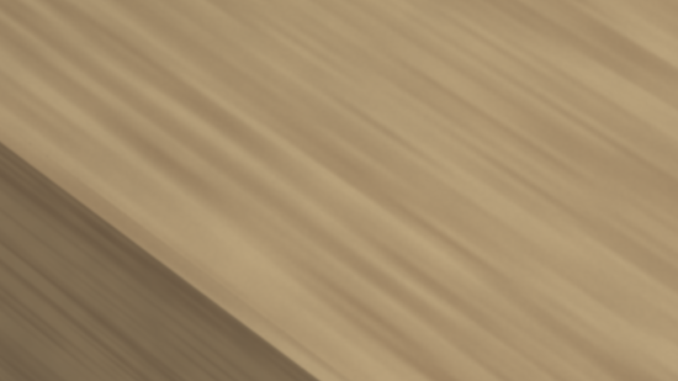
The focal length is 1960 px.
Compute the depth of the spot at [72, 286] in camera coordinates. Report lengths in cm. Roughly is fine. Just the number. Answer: 43
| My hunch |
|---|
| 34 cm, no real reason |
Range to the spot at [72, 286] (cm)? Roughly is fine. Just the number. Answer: 43
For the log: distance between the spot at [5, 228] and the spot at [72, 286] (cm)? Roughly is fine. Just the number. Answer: 2
